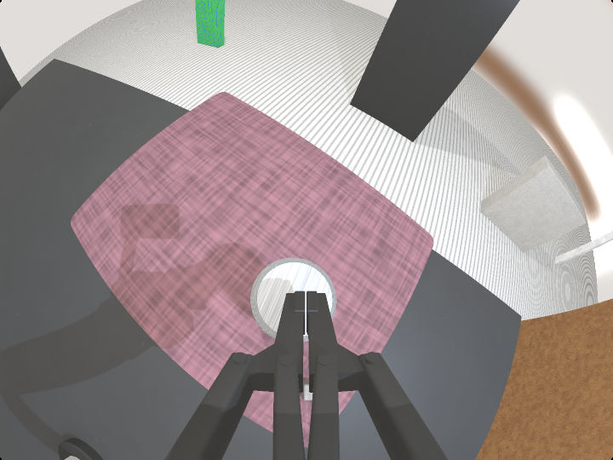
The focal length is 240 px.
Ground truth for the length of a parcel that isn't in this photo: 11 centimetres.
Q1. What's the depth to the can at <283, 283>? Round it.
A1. 14 centimetres or so.

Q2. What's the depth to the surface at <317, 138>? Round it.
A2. I'd say 117 centimetres.

